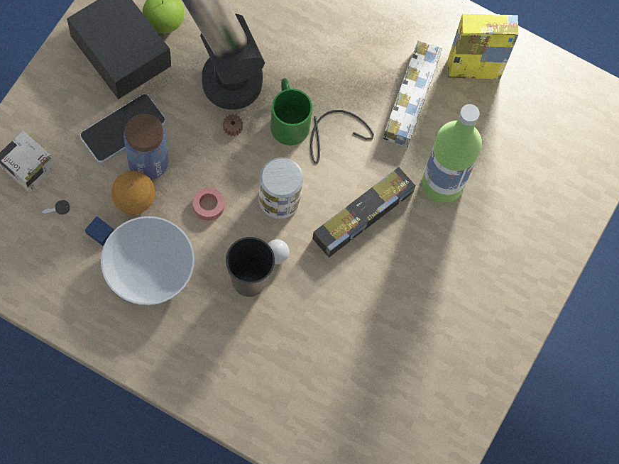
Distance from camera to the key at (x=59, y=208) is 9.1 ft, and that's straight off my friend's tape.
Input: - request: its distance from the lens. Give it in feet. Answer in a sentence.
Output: The key at (x=59, y=208) has a depth from the camera of 9.1 ft.
